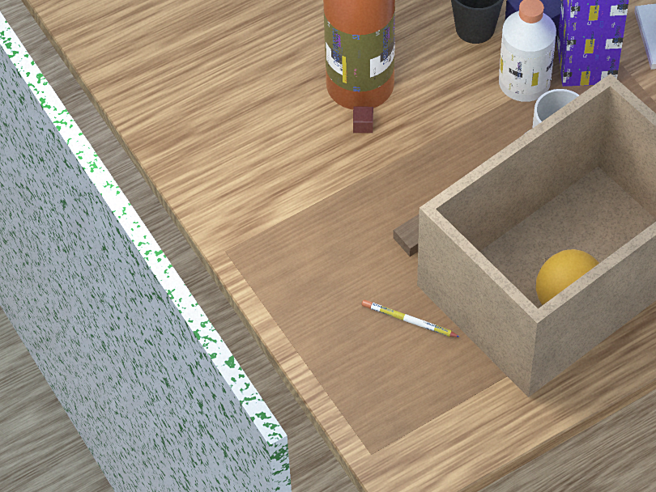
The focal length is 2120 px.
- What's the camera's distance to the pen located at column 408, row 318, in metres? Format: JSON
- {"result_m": 2.54}
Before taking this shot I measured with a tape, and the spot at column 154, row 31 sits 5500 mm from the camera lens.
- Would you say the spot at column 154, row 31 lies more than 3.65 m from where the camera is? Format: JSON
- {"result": true}
